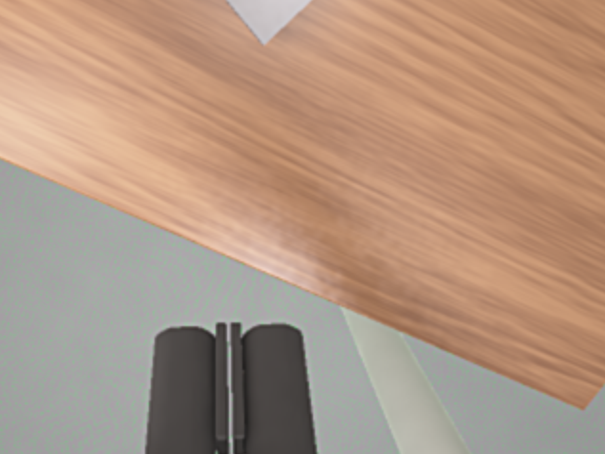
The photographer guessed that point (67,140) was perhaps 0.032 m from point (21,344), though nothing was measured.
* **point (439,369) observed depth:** 1.4 m
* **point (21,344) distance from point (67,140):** 1.132 m
